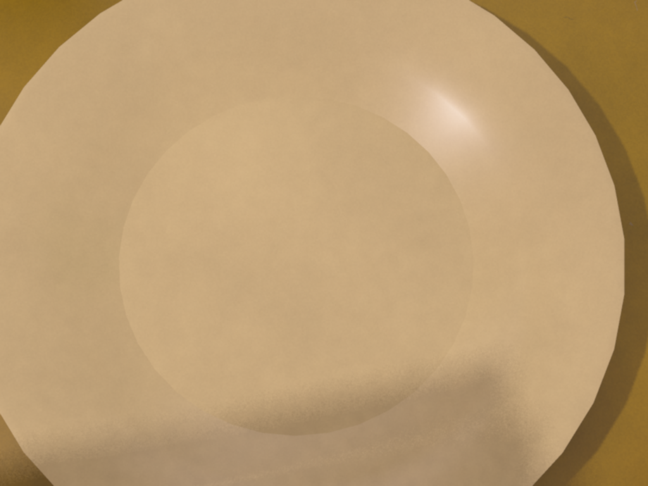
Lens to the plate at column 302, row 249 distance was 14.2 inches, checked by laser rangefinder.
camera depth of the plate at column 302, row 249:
14.2 inches
